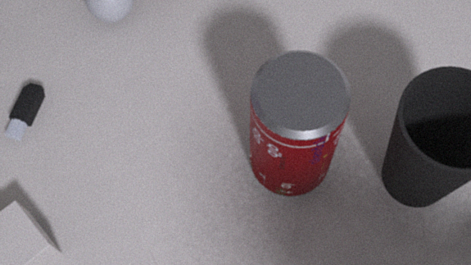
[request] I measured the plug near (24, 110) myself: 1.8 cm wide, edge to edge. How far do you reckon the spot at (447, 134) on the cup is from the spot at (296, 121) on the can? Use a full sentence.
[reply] From the spot at (447, 134) on the cup to the spot at (296, 121) on the can it is 14.3 cm.
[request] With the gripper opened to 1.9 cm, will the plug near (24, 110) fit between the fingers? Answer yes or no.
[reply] yes
